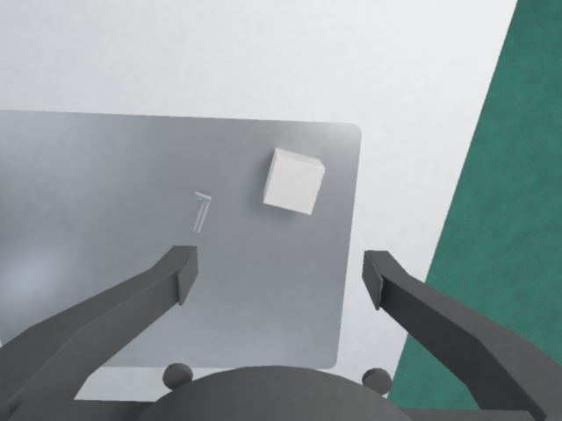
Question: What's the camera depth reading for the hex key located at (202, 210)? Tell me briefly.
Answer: Somewhere near 37.3 centimeters.

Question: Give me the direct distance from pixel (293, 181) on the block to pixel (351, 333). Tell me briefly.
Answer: 22.3 centimeters

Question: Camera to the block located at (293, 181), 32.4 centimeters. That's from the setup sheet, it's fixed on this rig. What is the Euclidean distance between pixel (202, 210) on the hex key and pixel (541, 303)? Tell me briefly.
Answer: Straight line: 149.9 centimeters.

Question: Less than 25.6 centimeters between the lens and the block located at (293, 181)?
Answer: no

